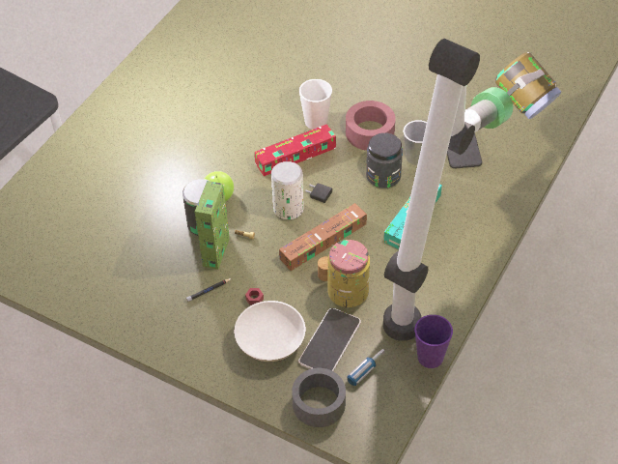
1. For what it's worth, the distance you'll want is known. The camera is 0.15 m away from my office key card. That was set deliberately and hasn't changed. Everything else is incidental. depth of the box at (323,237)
2.38 m
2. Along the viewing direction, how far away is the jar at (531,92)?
2.21 m
